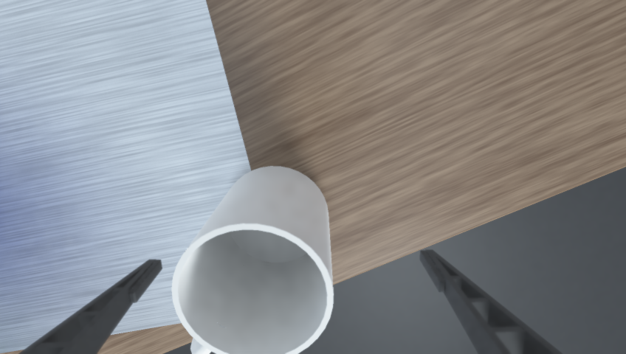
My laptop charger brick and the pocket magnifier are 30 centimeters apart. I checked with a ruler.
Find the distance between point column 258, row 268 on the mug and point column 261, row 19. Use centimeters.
17.1
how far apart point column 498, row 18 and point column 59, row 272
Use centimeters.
36.7
